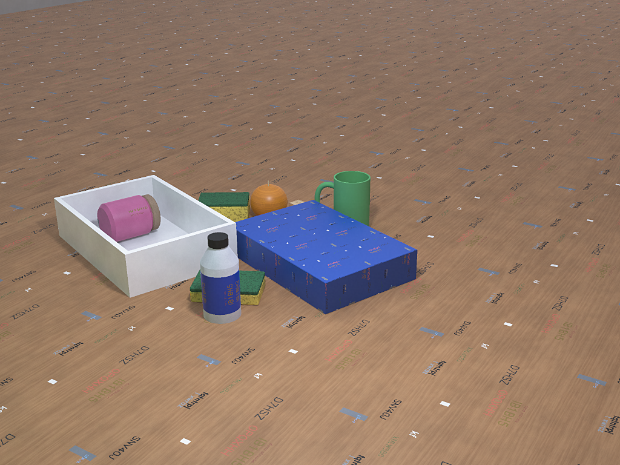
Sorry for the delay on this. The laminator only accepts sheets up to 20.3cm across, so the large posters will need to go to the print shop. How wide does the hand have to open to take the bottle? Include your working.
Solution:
Depth ≈ 114.7 cm
Endpoints: (201, 279), (239, 277)
Apparent size = sqrt((239 - 201)^2 + (279 - 277)^2) = 38 px
Focal length ≈ 790 px
Physical size = depth * apparent size / focal length = 114.7 * 38 / 790 = 5.5 cm
